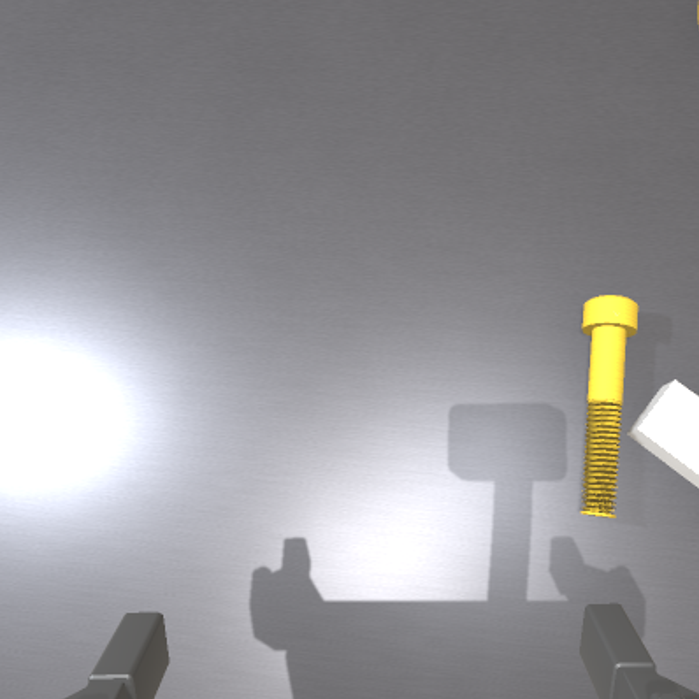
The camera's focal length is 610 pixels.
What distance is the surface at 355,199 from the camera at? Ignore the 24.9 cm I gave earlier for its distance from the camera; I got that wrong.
33.1 cm
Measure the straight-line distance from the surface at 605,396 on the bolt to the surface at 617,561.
7.6 cm
